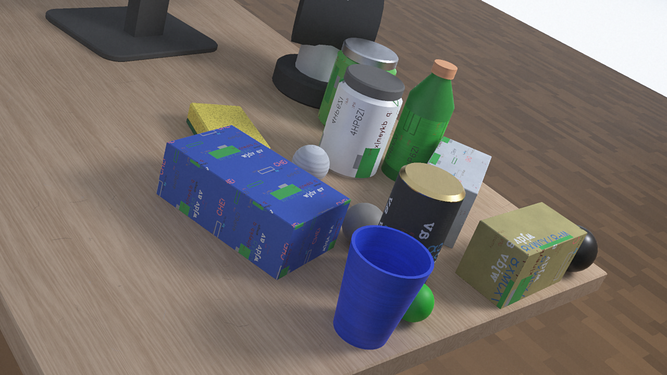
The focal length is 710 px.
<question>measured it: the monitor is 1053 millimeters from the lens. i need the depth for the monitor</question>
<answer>It's 1053 millimeters, as stated.</answer>
